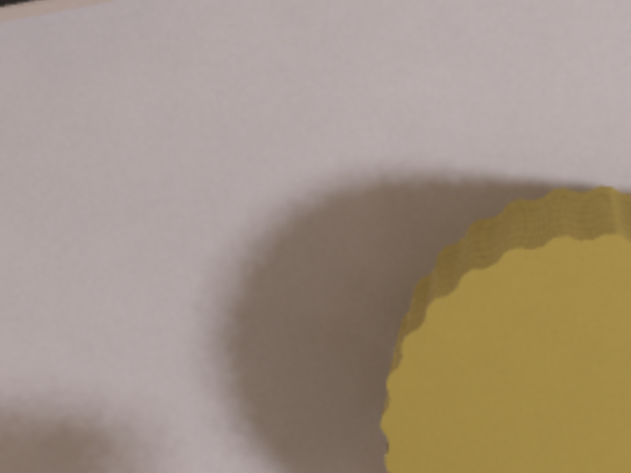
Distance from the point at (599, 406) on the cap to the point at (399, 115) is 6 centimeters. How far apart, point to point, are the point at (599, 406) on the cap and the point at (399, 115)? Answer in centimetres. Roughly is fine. 6 centimeters
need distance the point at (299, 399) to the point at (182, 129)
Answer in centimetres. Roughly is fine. approximately 6 centimeters
